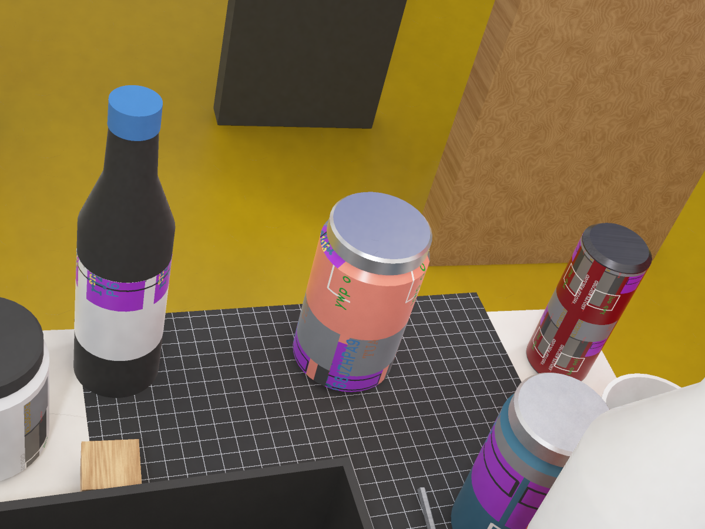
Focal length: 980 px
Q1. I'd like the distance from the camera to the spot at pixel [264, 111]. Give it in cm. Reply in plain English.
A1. The camera is separated from the spot at pixel [264, 111] by 238.3 cm.

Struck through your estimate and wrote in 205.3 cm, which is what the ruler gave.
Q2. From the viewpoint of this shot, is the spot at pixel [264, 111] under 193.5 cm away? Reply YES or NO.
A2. NO

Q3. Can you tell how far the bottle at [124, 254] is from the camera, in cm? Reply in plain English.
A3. The bottle at [124, 254] has a depth from the camera of 51.2 cm.

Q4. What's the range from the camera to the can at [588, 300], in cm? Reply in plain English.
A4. The z-distance from the camera to the can at [588, 300] is 62.2 cm.

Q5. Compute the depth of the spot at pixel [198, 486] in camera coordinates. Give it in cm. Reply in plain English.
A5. The spot at pixel [198, 486] sits 48.7 cm from the camera.

